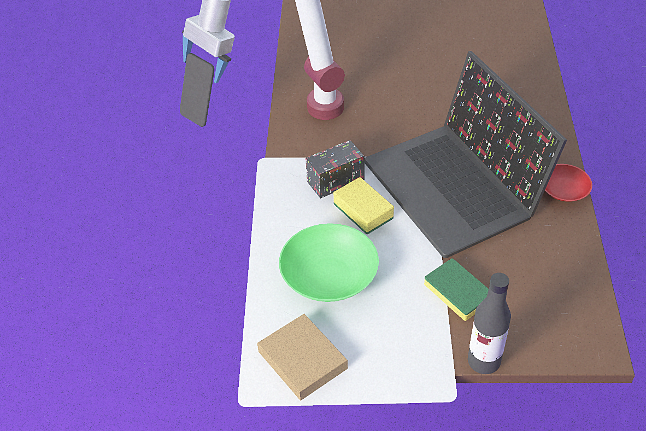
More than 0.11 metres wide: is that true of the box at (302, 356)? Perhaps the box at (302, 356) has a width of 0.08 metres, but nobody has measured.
Yes.
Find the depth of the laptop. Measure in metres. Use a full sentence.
Seen from the camera, the laptop lies at a depth of 1.88 metres.
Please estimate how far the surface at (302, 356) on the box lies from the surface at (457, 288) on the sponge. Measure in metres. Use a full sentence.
From the surface at (302, 356) on the box to the surface at (457, 288) on the sponge it is 0.32 metres.
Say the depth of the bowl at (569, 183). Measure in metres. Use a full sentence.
The bowl at (569, 183) has a depth from the camera of 1.86 metres.
